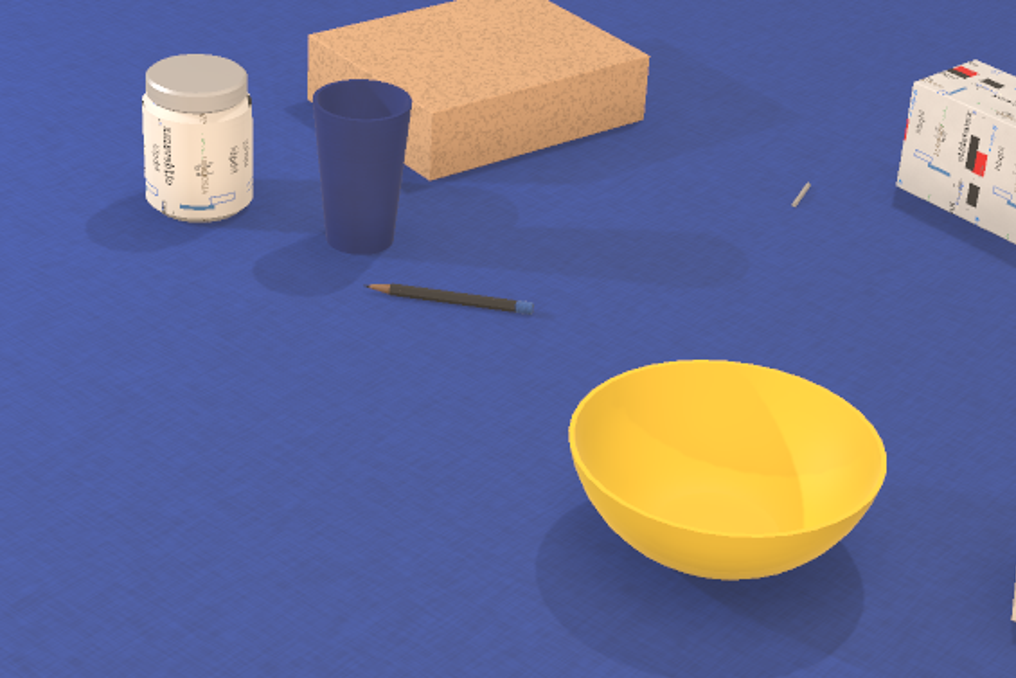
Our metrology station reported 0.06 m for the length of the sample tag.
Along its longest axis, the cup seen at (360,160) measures 0.12 m.
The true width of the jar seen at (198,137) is 0.07 m.
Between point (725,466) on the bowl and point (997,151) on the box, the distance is 0.41 m.
